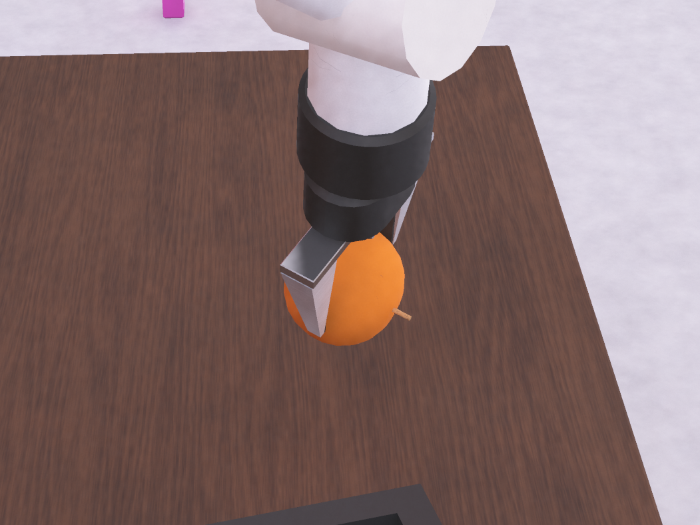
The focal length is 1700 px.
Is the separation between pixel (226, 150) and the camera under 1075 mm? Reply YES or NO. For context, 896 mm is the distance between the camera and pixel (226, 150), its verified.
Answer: YES
